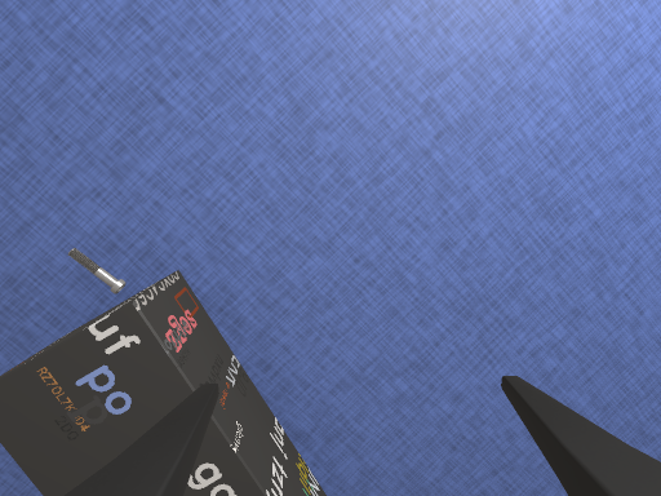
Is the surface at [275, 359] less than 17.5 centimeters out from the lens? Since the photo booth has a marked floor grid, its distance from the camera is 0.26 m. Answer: No.
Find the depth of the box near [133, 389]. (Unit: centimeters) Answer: Depth: 17.7 centimeters.
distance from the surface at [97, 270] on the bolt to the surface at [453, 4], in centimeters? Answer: Straight line: 26.2 centimeters.
